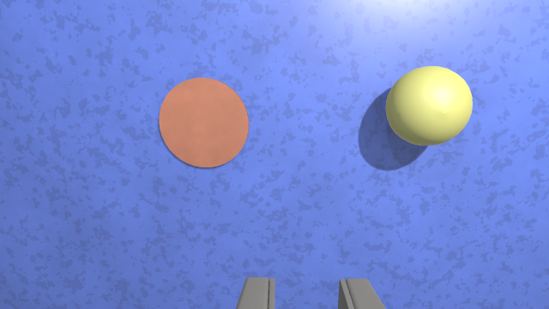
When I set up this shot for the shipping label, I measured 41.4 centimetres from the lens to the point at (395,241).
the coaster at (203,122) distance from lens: 38.3 centimetres.
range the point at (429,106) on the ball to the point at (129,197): 35.9 centimetres.
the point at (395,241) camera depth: 41.4 centimetres.
